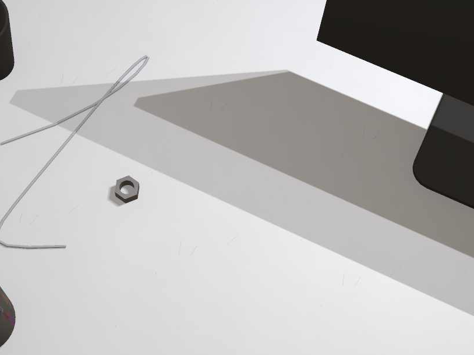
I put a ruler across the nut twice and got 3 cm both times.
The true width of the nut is 3 cm.
